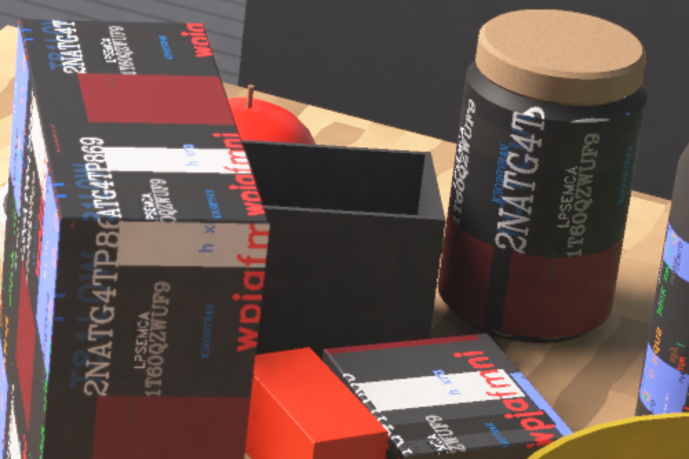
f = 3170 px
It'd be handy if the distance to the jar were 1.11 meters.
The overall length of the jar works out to 0.14 meters.
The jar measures 0.07 meters across.
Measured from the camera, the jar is 1.31 meters away.
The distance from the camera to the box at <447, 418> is 1.23 meters.
